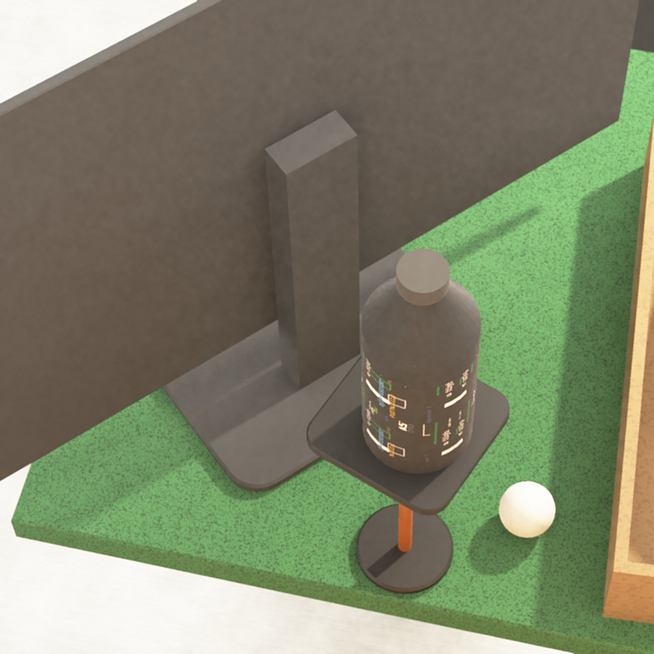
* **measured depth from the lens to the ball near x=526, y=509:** 54.1 inches
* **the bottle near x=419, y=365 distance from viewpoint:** 43.8 inches
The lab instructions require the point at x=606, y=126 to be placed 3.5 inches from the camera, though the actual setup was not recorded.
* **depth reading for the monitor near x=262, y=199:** 50.8 inches
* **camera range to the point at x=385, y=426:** 46.5 inches
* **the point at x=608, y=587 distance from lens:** 52.8 inches
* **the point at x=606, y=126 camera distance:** 59.3 inches
